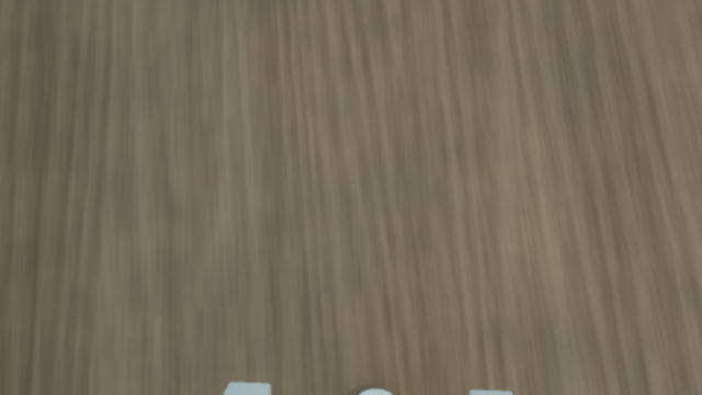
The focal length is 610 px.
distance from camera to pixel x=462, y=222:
298 mm.
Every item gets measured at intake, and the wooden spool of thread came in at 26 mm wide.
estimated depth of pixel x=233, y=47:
328 mm.
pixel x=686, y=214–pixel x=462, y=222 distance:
106 mm.
